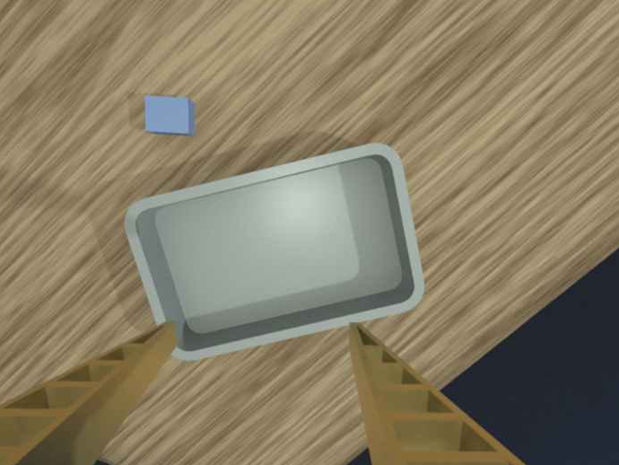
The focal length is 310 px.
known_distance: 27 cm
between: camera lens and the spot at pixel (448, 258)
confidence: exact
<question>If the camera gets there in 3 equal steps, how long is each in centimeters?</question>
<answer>9 cm.</answer>
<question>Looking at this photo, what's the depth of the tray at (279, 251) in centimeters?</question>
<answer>Approximately 26.3 cm.</answer>
